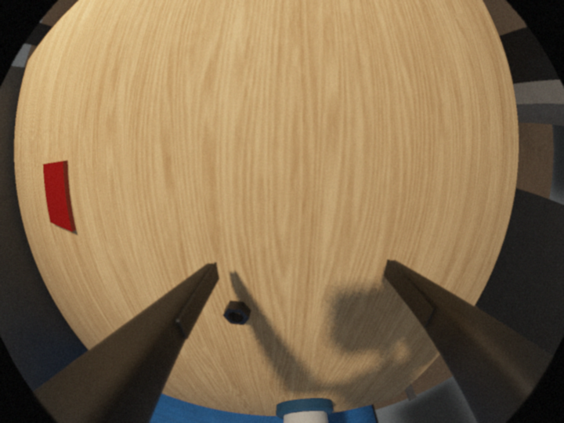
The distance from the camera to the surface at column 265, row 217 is 3.9in.
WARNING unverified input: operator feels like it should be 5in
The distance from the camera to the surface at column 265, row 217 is 3.9in.
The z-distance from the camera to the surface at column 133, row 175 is 3.7in.
